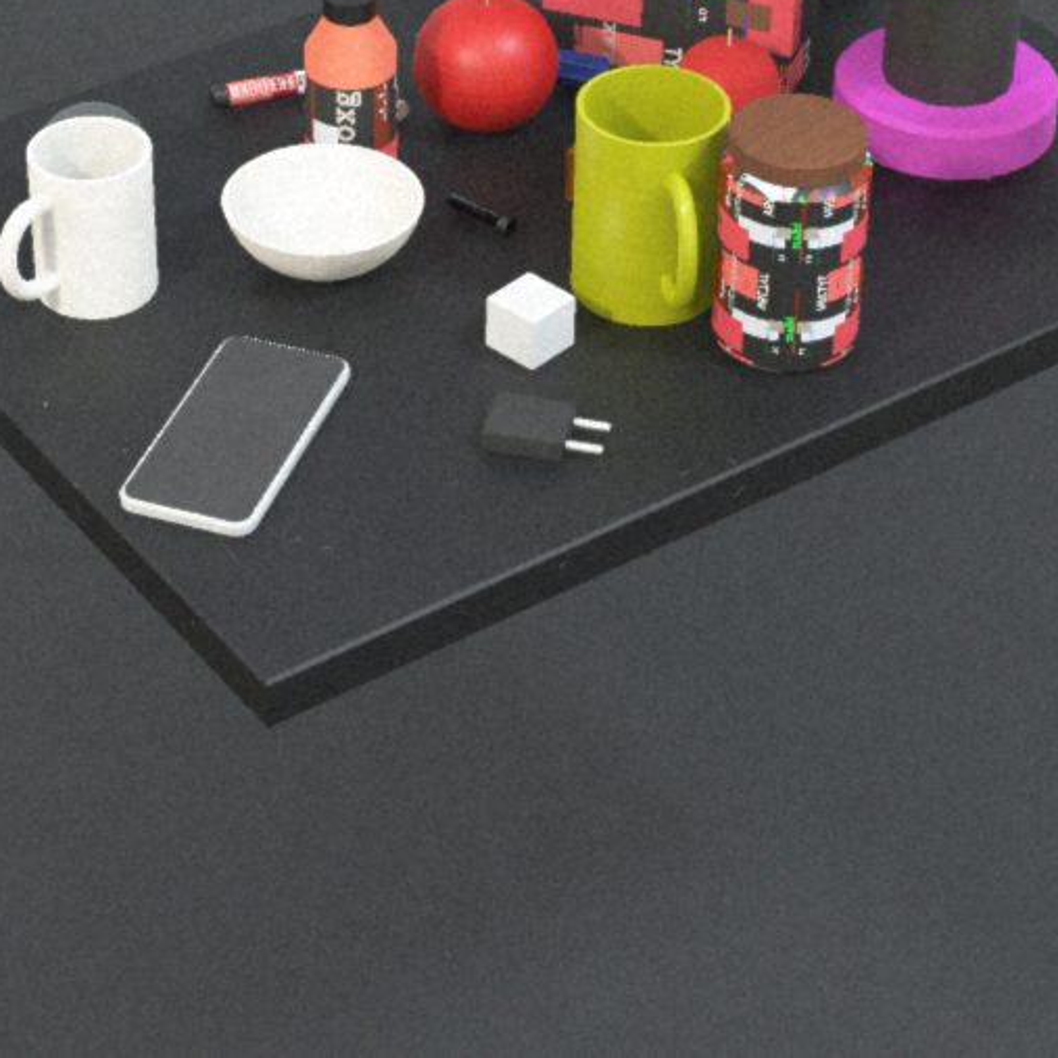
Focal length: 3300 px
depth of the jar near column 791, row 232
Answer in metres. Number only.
1.66

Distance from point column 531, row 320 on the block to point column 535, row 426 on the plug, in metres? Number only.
0.07

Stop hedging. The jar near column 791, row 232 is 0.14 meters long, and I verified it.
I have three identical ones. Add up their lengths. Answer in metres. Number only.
0.42

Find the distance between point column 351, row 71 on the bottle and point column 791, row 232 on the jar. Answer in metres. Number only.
0.28

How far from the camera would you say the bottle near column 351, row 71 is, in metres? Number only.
1.79

